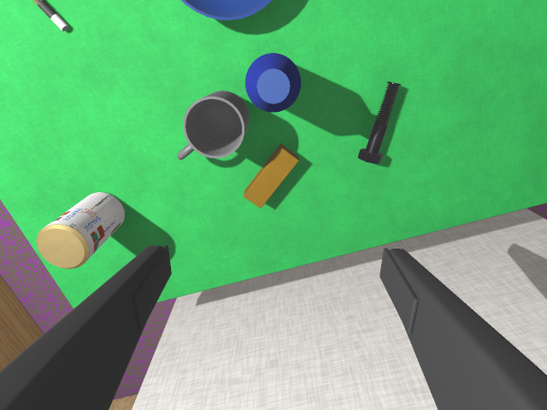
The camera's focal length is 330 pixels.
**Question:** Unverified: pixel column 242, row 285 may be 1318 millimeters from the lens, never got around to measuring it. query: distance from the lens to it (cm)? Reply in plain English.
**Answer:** The camera is separated from pixel column 242, row 285 by 100.4cm.

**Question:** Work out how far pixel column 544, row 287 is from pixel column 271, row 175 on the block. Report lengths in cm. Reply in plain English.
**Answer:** A string stretched from pixel column 271, row 175 on the block to pixel column 544, row 287 would measure 63.1cm.

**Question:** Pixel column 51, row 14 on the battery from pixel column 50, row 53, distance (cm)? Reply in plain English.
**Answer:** The Euclidean distance from pixel column 51, row 14 on the battery to pixel column 50, row 53 measures 4.9cm.

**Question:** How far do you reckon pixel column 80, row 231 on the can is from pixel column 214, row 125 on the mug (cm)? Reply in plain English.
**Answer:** Pixel column 80, row 231 on the can and pixel column 214, row 125 on the mug are 22.7cm apart.

